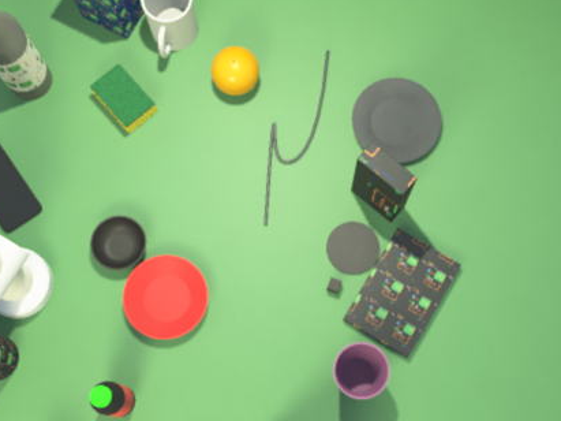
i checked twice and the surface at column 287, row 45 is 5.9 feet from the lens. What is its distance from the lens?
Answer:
5.9 feet
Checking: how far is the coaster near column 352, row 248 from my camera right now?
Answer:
5.5 feet
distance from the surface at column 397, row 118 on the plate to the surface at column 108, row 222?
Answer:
1.9 feet
